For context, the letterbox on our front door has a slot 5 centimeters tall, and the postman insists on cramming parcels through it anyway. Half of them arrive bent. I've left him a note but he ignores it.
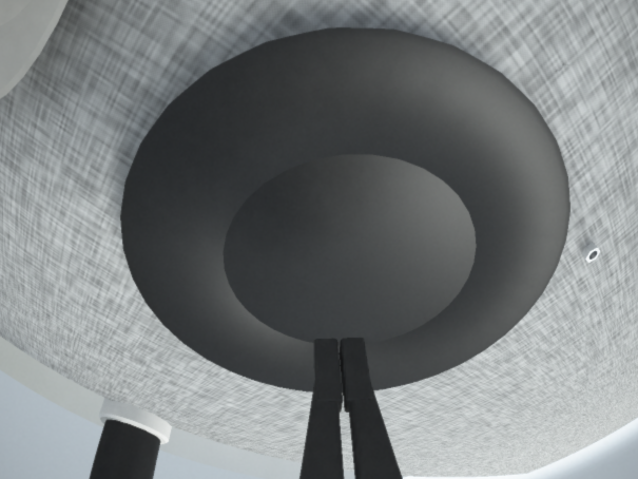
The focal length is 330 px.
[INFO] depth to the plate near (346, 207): 13 centimeters
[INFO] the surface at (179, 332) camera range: 16 centimeters
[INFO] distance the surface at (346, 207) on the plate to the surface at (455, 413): 27 centimeters
